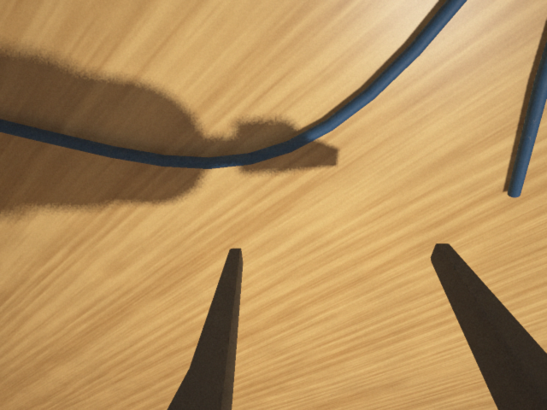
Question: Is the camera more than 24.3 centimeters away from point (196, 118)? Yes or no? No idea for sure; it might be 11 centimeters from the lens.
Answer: no

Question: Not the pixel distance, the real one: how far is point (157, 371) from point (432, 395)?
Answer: ~30.3 centimeters

